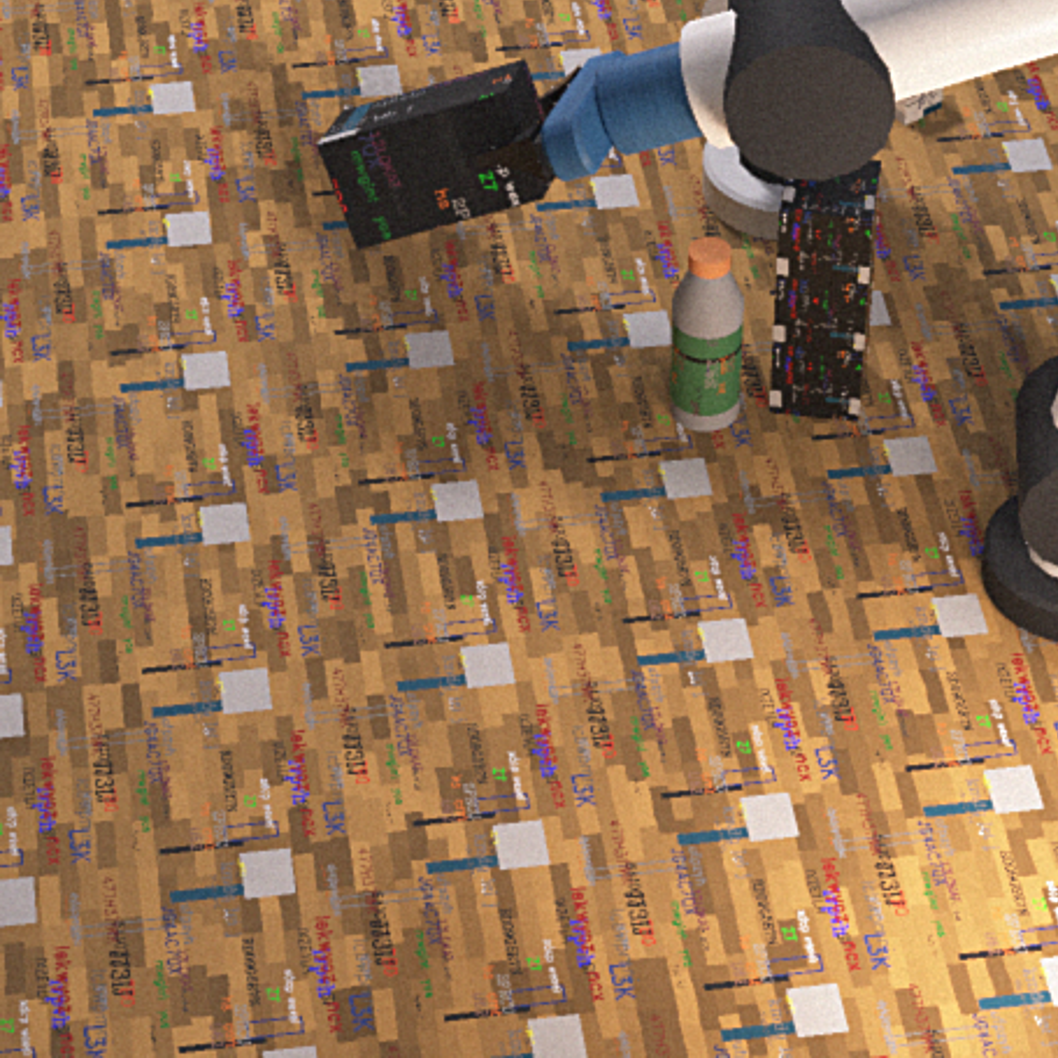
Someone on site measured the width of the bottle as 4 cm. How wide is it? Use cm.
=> 4 cm
